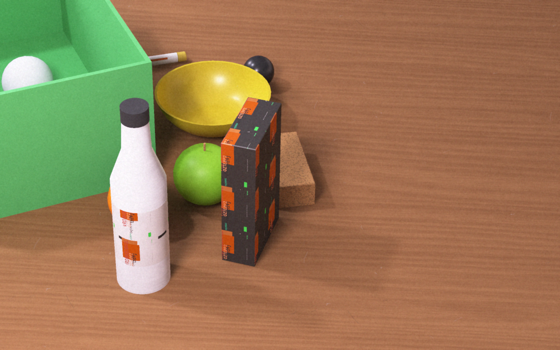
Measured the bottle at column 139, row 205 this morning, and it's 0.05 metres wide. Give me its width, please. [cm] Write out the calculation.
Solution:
True size ≈ 5.0 cm (your figure)
There's nothing to calculate: the width is 5.0 cm.
